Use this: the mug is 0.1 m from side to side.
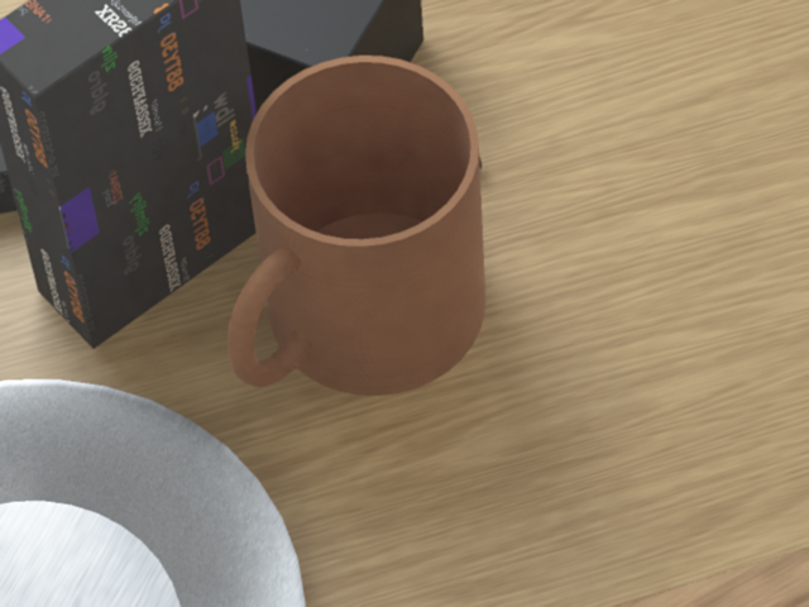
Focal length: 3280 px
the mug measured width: 0.1 m
